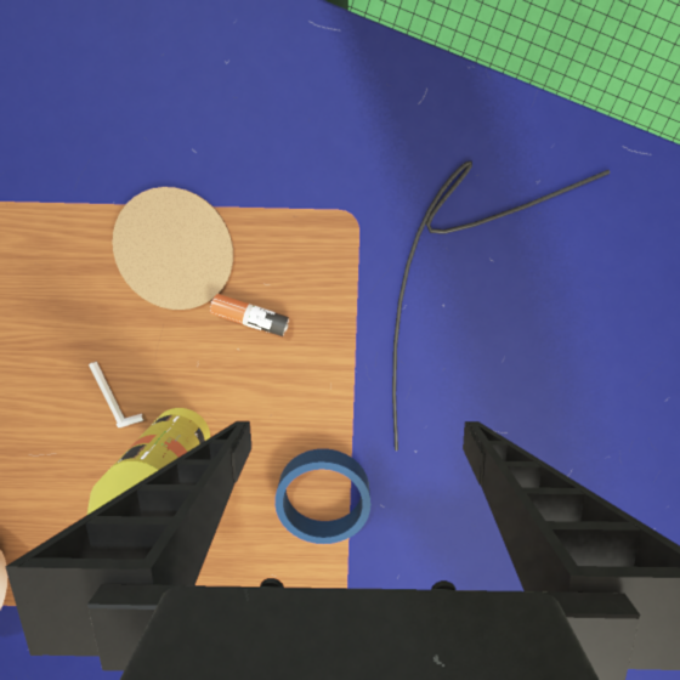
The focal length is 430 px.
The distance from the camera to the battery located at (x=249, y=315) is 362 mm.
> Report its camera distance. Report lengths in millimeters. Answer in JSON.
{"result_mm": 362}
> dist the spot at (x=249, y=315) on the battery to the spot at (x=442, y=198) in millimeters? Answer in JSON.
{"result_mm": 187}
